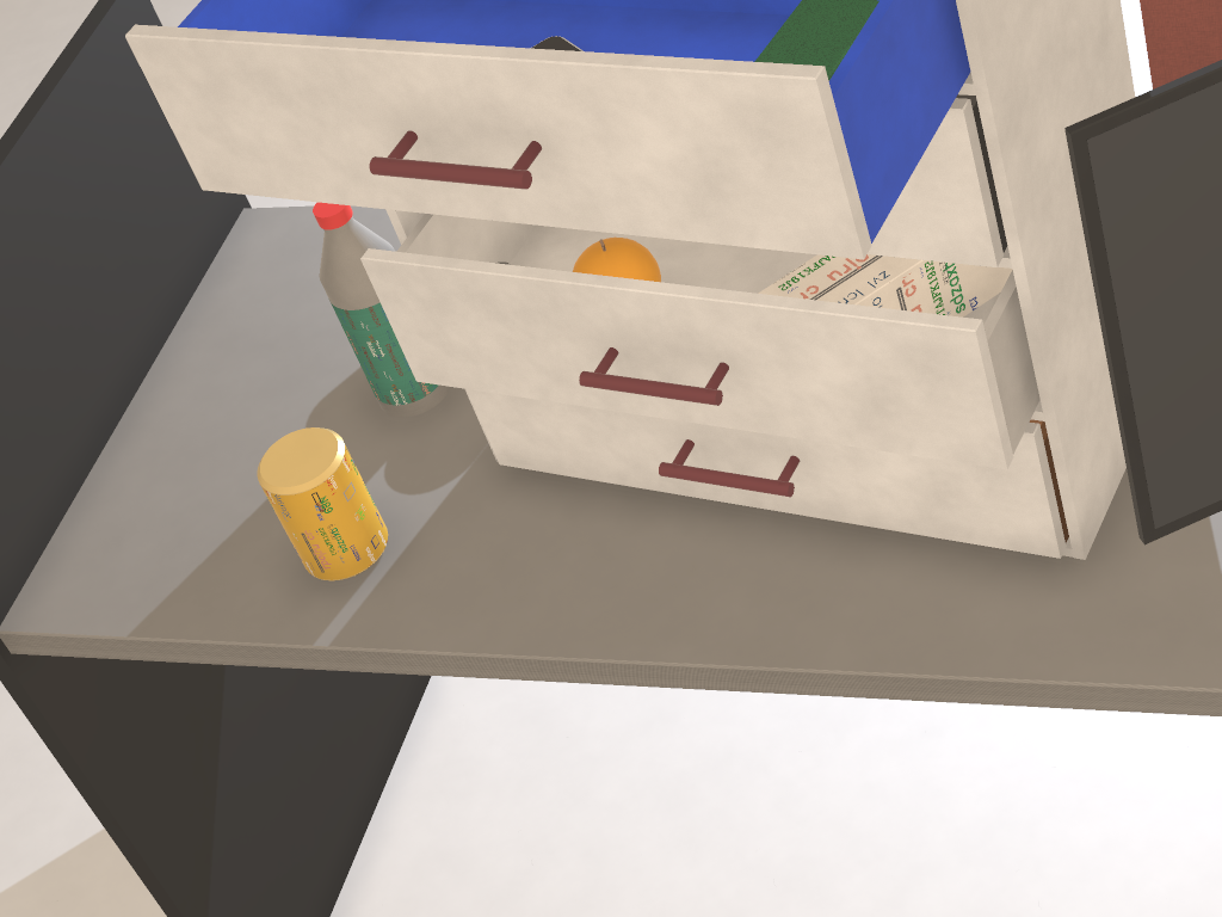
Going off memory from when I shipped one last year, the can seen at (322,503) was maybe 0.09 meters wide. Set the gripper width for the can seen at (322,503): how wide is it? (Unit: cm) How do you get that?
Depth ~ 185.3 cm
Edge pixels: (281, 524), (364, 483)
Size in the image = sqrt((364 - 281)**2 + (524 - 483)**2) = 93 px
Focal length ~ 2330 px
Physical size = depth * size in the image / focal length = 185.3 * 93 / 2330 = 7.4 cm
